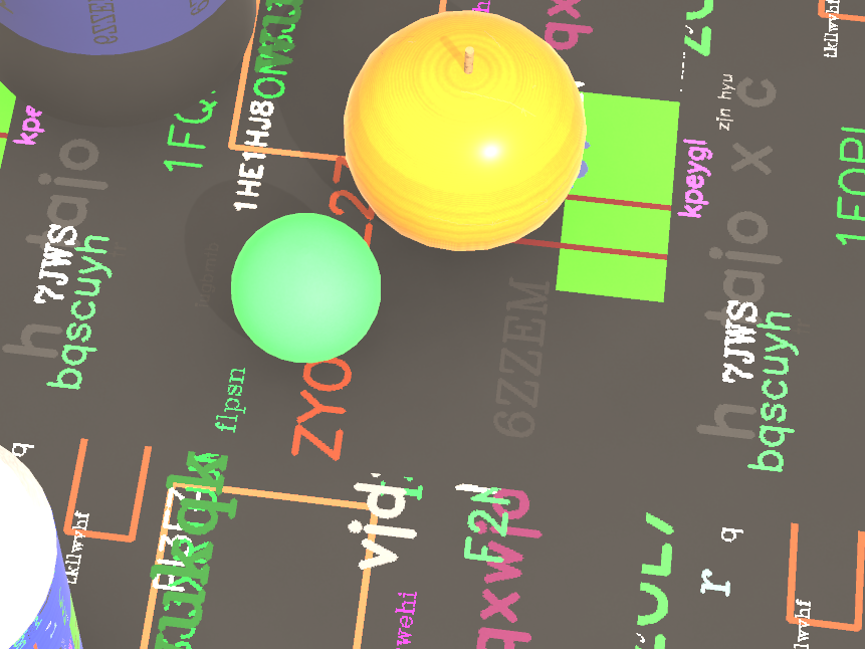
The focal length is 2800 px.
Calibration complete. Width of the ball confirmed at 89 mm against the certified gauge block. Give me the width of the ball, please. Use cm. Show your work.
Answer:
Actual span = 8.9 cm (given)
There's nothing to calculate: the width is 8.9 cm.
